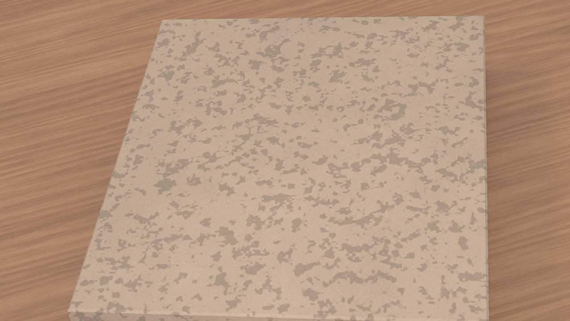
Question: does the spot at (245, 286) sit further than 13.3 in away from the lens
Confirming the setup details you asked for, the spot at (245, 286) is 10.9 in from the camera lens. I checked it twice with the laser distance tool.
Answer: No.

